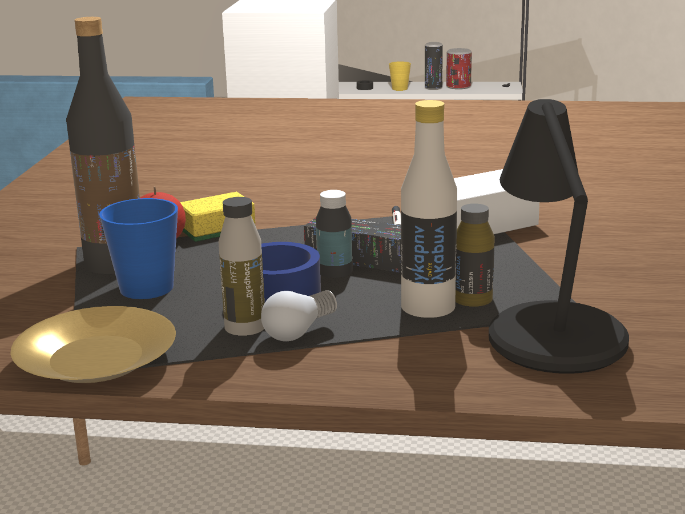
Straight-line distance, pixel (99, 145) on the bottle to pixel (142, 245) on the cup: 5.4 in.
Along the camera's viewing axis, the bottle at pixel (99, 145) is 48.6 in out.
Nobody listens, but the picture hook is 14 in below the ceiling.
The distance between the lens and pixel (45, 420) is 106.6 in.
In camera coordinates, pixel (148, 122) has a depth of 77.1 in.
